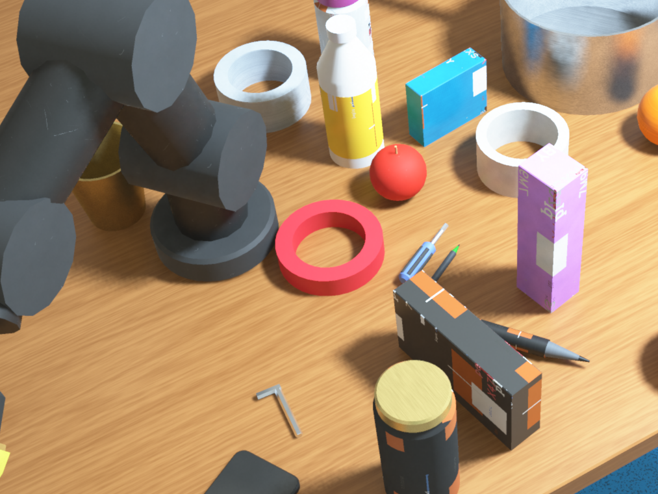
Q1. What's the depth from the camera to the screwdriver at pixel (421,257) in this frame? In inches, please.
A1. Around 47.7 inches.

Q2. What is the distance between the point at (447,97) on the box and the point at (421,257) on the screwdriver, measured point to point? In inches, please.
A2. Around 7.9 inches.

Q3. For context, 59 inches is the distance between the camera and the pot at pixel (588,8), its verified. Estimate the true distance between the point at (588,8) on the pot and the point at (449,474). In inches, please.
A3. Around 28.2 inches.

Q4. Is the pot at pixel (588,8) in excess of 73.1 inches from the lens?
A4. No.

